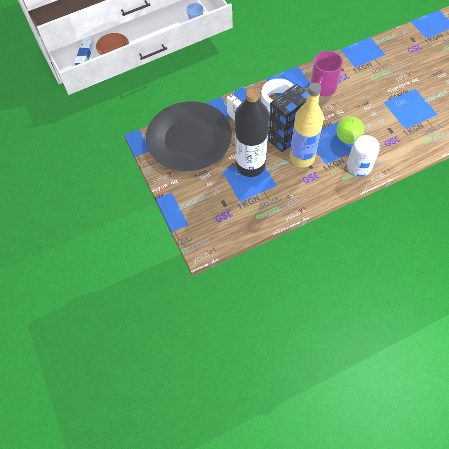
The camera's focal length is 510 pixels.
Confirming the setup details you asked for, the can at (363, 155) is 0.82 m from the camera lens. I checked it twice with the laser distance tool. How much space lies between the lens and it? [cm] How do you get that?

Distance ~ 82.0 cm, as given
There's nothing to calculate: the depth is 82.0 cm.
